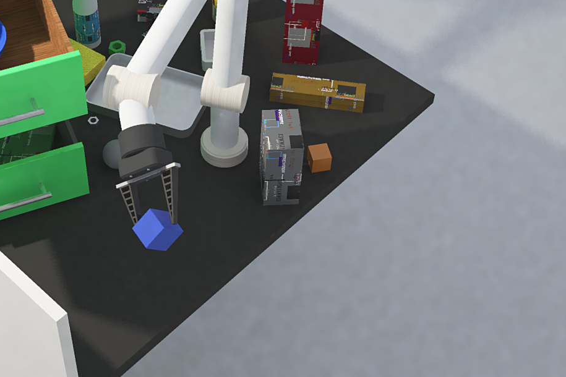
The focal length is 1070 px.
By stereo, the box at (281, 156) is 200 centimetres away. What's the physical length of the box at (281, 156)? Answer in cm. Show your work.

Depth = 200.0 cm (your figure)
Endpoints: (281, 109), (281, 204)
Span in the image = 204 - 109 = 95 px
Physical span = depth * span in the image / focal length = 200.0 * 95 / 1070 = 17.8 cm
